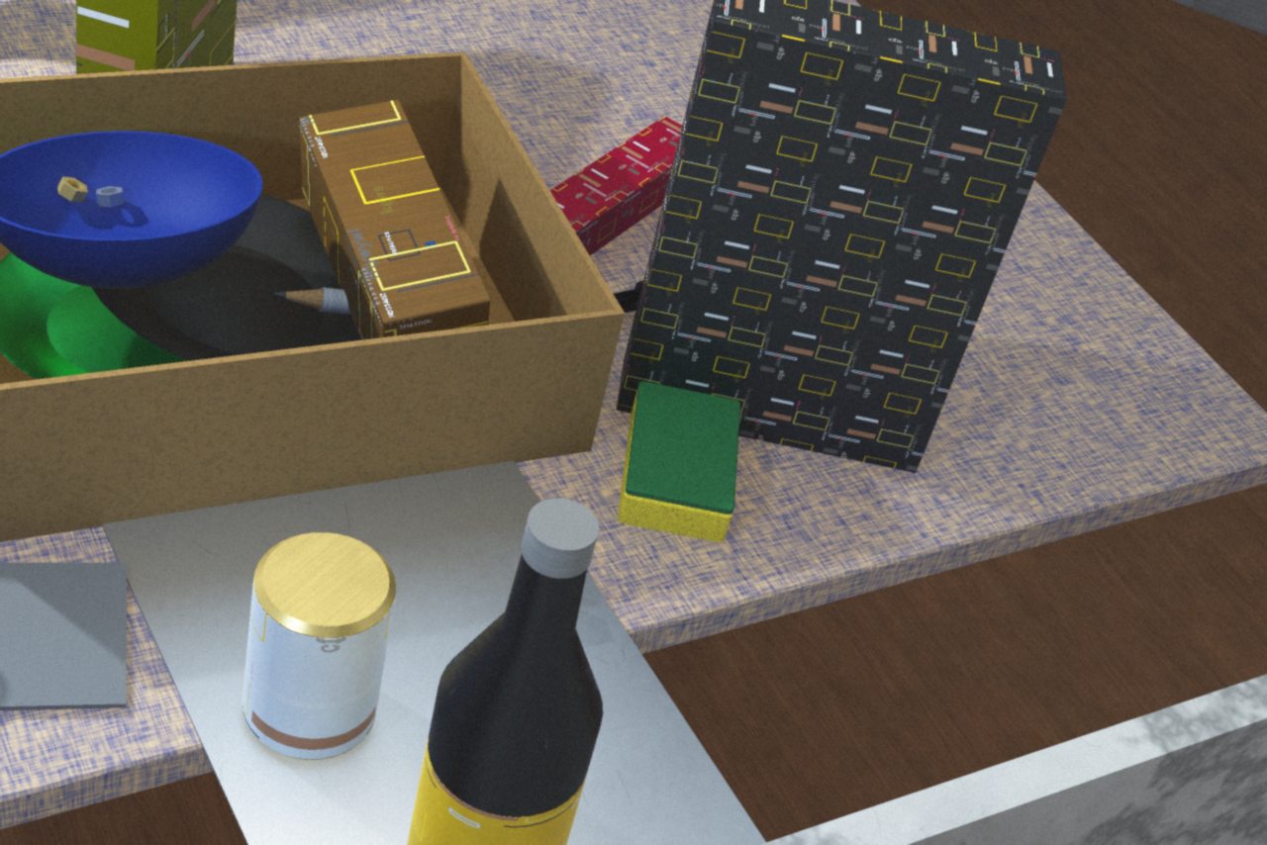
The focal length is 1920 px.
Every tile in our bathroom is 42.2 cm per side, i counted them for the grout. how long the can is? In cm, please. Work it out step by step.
Depth: about 103.2 cm
Edge pixels: (303, 759), (331, 533)
Span in the image = sqrt((331 - 303)^2 + (759 - 533)^2) = 228 px
Real span = depth * span in the image / focal length = 103.2 * 228 / 1920 = 12.3 cm
